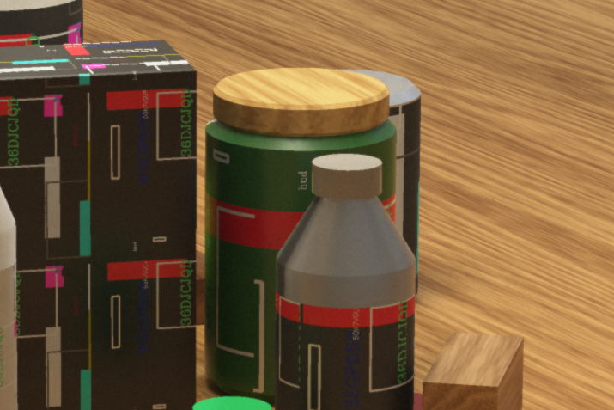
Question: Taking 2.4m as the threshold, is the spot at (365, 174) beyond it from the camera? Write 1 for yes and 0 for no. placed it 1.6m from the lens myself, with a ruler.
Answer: 0

